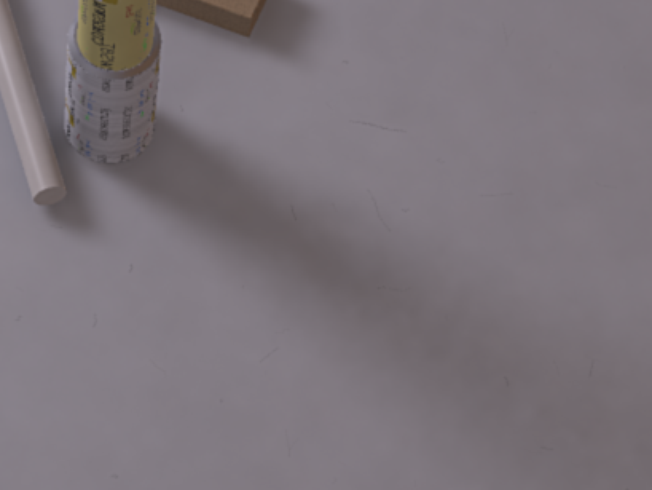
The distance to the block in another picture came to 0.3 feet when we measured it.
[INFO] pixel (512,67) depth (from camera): 8.2 feet
